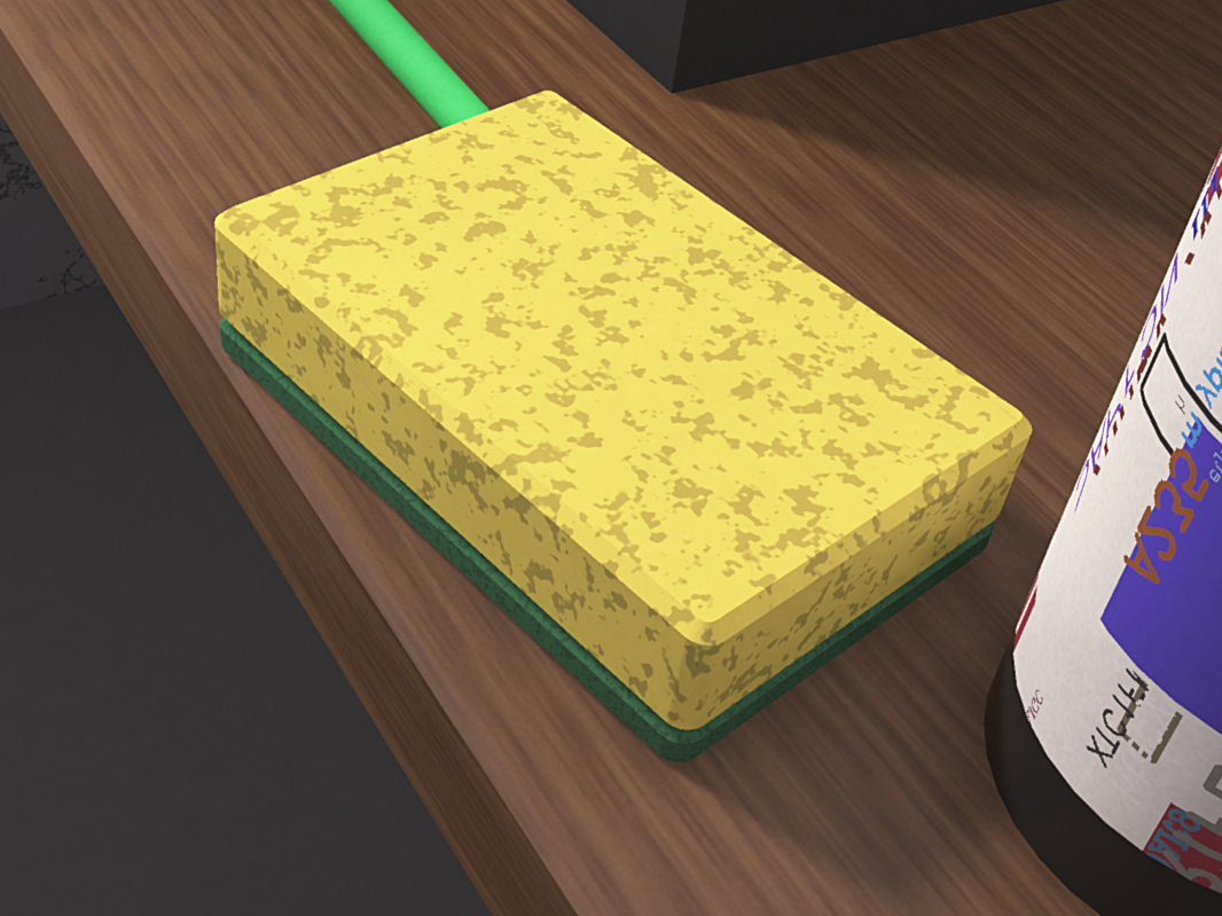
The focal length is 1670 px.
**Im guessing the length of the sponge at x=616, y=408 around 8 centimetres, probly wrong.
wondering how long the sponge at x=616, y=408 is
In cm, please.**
10.9 centimetres.

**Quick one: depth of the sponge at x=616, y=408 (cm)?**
23.2 centimetres.

